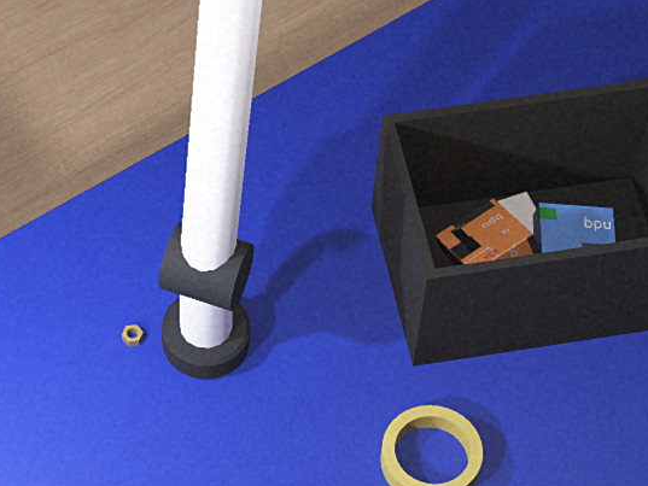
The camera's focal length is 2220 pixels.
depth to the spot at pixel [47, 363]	2.29 metres
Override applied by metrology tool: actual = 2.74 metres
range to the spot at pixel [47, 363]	2.74 metres
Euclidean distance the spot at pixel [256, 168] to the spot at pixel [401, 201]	0.3 metres
